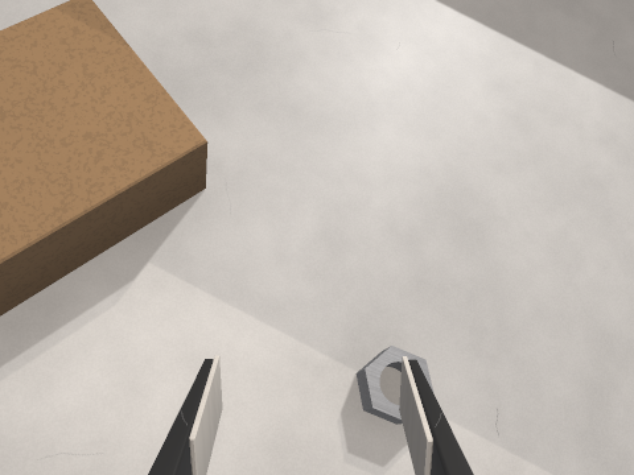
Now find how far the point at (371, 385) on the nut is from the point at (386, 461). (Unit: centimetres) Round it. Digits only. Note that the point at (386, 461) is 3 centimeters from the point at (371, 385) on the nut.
3
